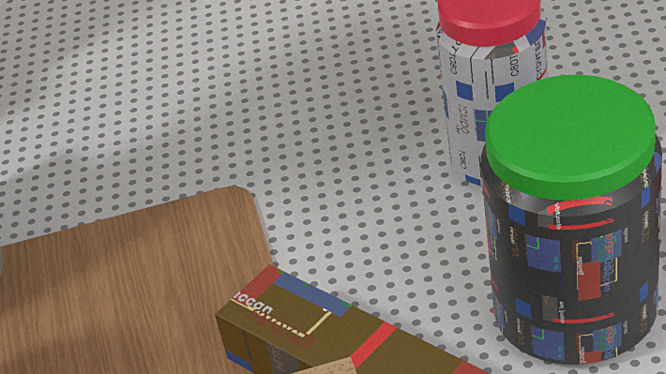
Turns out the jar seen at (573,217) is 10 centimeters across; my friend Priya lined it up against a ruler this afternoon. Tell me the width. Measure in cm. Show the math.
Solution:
Physical span = 10.0 cm (from the question)
So the width is 10.0 cm.
